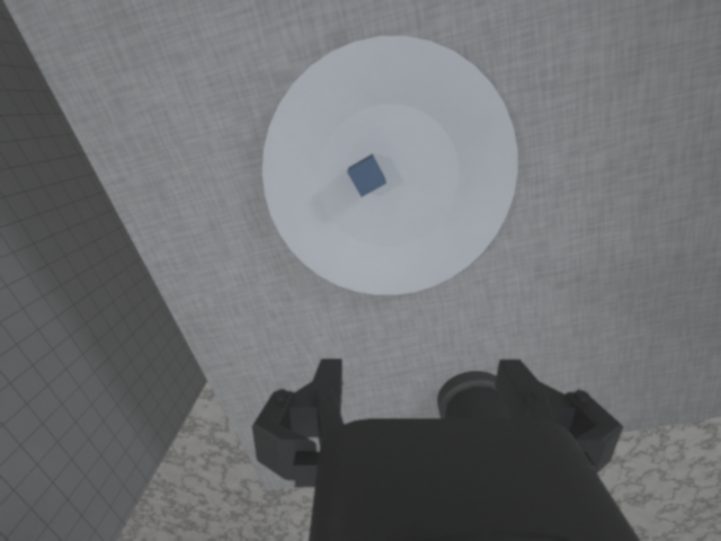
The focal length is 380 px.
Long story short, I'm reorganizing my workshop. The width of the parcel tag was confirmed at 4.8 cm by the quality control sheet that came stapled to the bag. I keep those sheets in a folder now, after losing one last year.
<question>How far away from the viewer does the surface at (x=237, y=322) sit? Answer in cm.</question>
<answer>About 43.7 centimeters</answer>
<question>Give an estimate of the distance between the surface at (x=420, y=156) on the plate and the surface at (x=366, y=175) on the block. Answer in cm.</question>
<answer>About 5.9 centimeters</answer>
